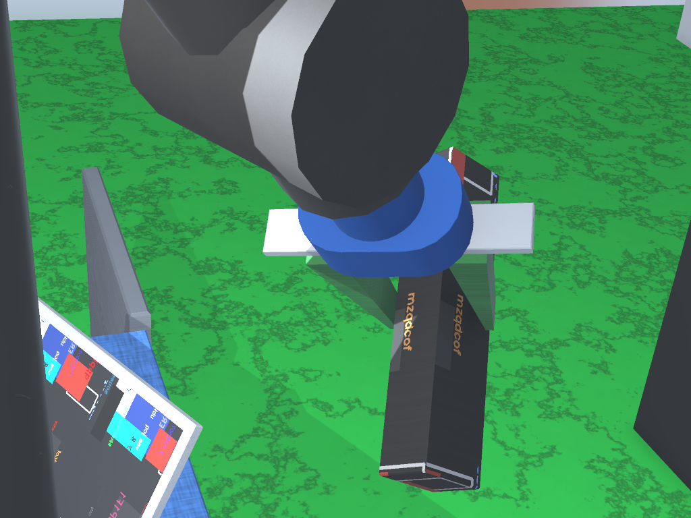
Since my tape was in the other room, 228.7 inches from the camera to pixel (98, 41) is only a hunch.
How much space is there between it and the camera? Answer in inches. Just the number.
165
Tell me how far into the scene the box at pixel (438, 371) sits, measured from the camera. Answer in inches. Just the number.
21.5
